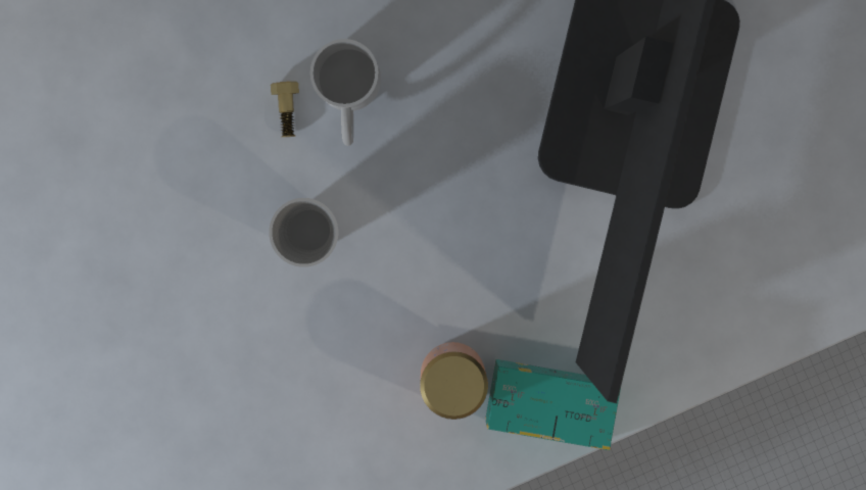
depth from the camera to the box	1.92 m.
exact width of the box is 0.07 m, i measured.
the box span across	0.07 m.
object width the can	0.07 m.
